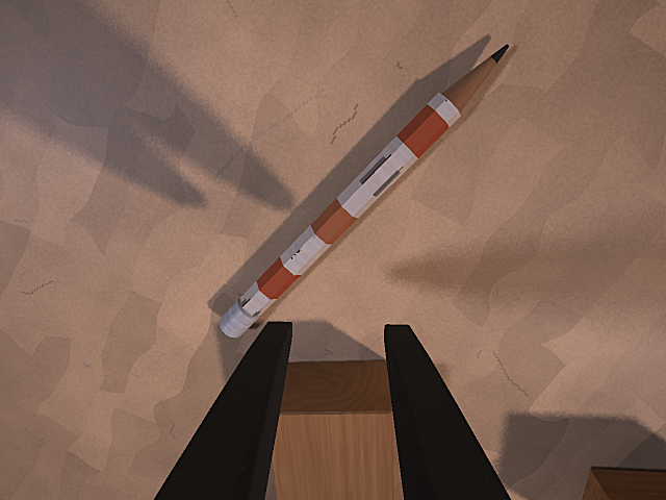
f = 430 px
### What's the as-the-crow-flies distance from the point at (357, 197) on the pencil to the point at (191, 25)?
About 63 mm

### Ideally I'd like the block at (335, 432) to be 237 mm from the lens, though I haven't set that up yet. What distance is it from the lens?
About 123 mm

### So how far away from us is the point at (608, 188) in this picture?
About 121 mm

